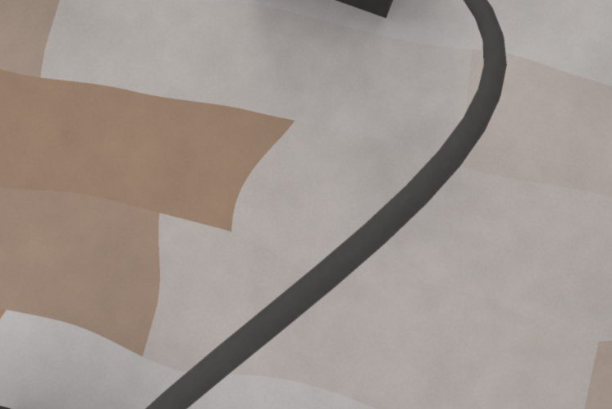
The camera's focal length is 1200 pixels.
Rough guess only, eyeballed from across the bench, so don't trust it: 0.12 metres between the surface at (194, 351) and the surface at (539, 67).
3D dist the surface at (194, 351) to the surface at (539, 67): 0.18 metres
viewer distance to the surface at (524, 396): 0.45 metres
